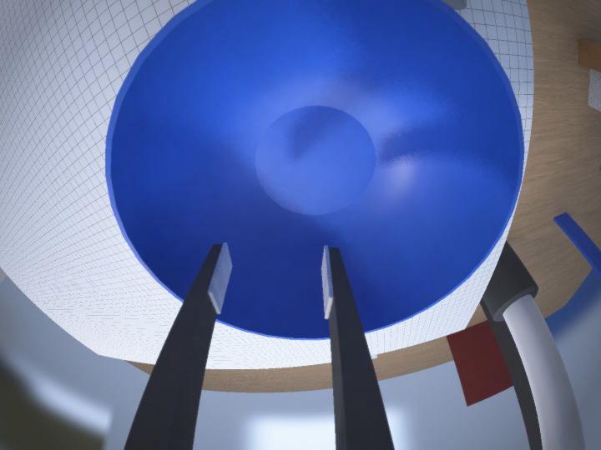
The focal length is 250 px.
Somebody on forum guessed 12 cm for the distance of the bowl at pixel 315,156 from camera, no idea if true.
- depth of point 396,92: 10.4 cm
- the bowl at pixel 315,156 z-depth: 14.1 cm
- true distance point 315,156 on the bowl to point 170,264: 10.4 cm
